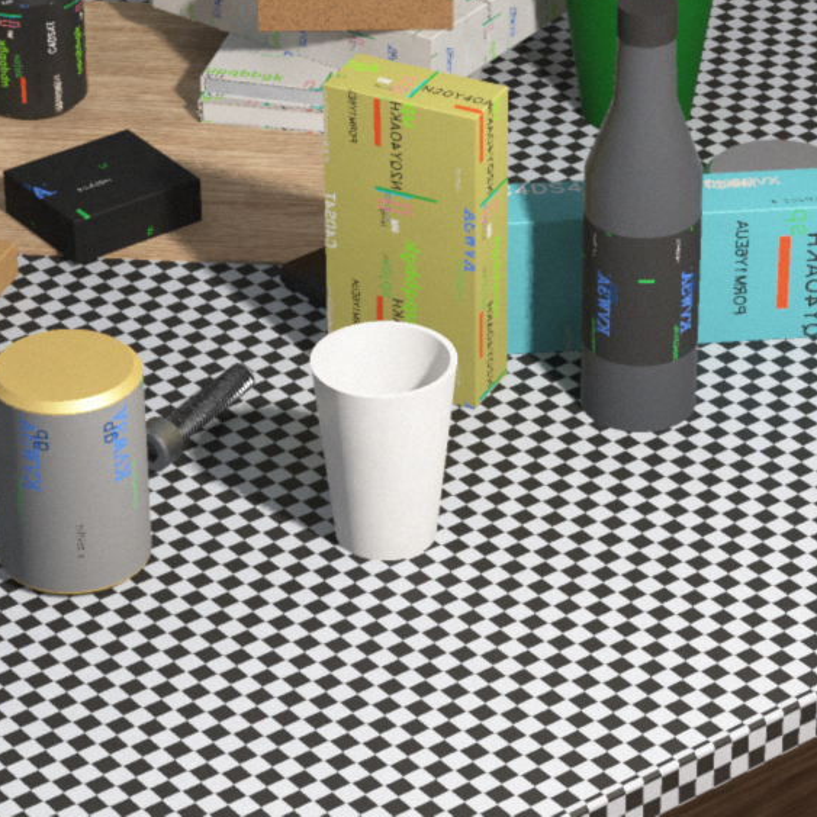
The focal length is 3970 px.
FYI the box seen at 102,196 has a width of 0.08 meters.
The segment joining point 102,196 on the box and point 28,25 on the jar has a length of 0.13 meters.
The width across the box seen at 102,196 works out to 0.08 meters.
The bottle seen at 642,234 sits 1.69 meters from the camera.
